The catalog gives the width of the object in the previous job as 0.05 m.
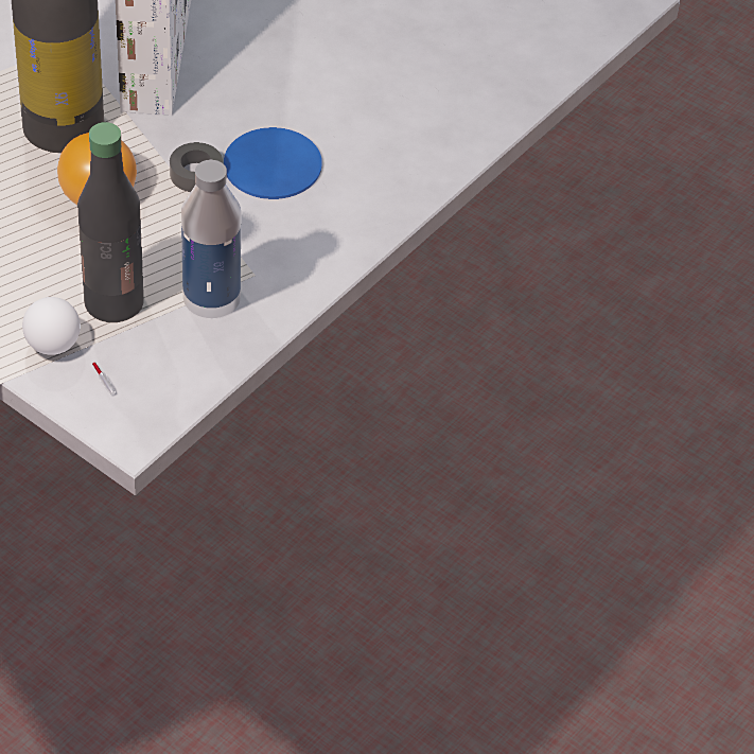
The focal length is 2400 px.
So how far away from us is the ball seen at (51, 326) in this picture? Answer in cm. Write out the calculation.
Real size: about 5.5 cm
Endpoints: (22, 326), (80, 326)
Apparent size = 80 - 22 = 58 px
Distance = focal length * real size / apparent size = 2400 * 5.5 / 58 = 227.6 cm
